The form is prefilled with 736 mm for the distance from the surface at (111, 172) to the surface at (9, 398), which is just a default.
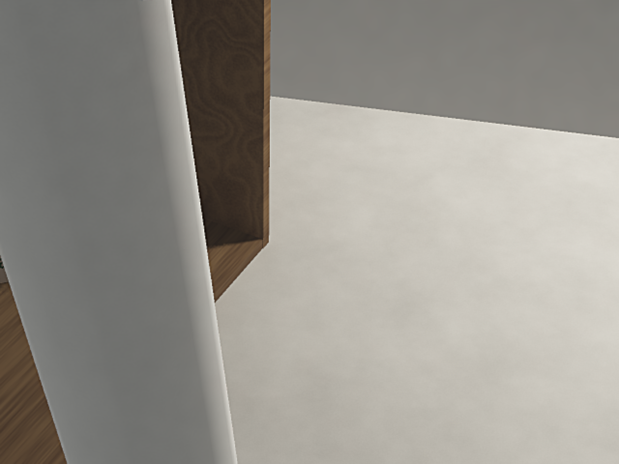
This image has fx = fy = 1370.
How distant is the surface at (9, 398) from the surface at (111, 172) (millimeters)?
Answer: 659 mm.
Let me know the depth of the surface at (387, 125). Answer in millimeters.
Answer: 1218 mm.
